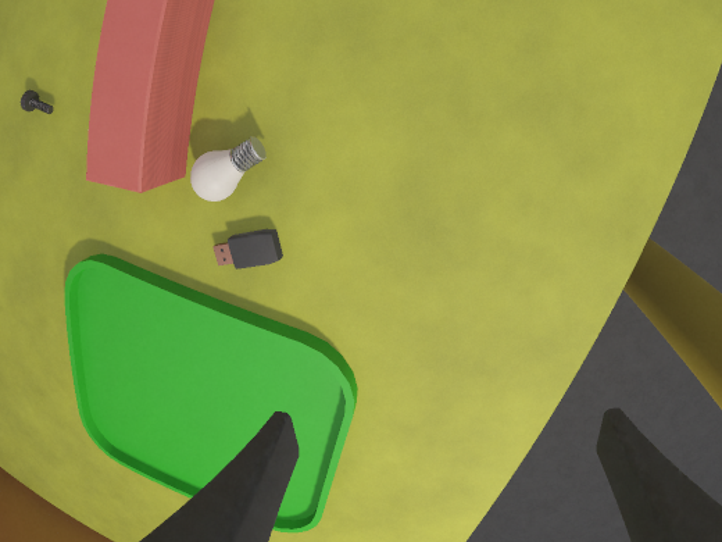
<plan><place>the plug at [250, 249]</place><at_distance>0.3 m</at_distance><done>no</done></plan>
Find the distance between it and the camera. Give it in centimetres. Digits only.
24.4
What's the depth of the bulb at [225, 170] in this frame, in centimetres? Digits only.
21.7
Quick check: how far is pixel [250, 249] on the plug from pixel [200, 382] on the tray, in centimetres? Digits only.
11.5
